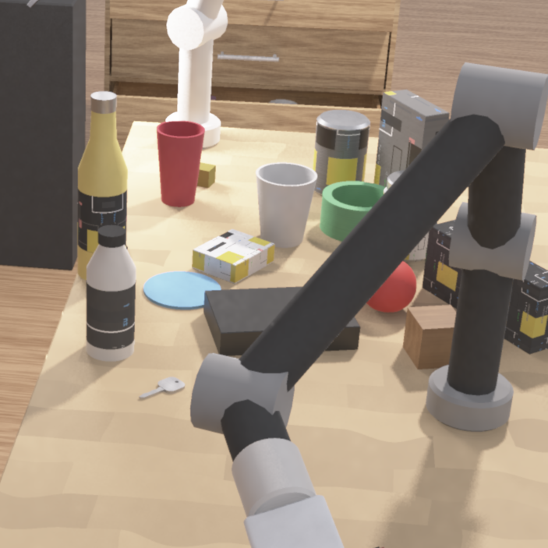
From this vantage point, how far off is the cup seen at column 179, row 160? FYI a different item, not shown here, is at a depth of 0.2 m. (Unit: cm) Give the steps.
True size ≈ 12.0 cm
Edge pixels: (180, 120), (180, 206)
Size in pixels = 206 - 120 = 86 px
Focal length ≈ 1370 px
Distance from the camera = focal length × true size / size in pixels = 1370 × 12.0 / 86 = 191.2 cm
